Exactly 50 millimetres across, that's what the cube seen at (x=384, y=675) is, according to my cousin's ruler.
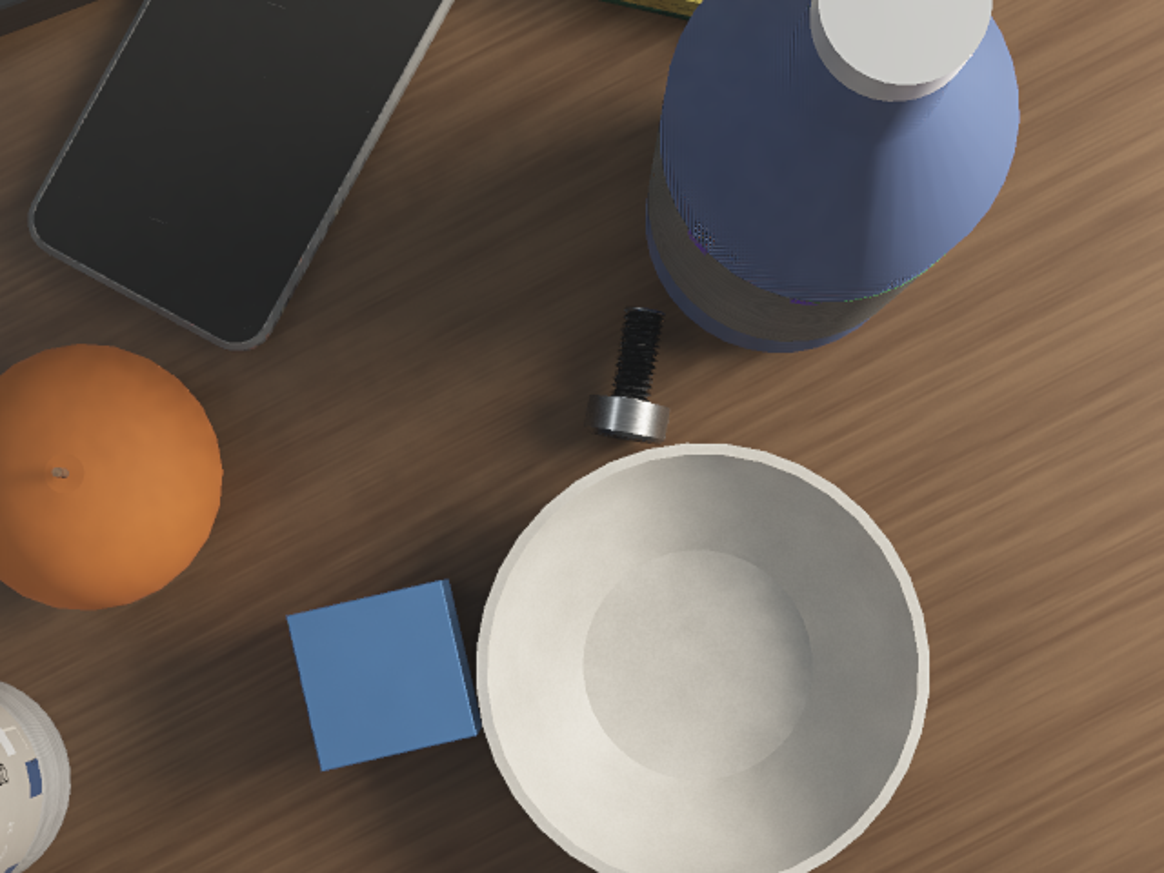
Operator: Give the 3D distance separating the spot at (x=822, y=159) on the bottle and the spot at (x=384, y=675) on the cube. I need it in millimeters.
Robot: 277
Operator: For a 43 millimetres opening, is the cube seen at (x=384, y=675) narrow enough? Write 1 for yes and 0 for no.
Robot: 0
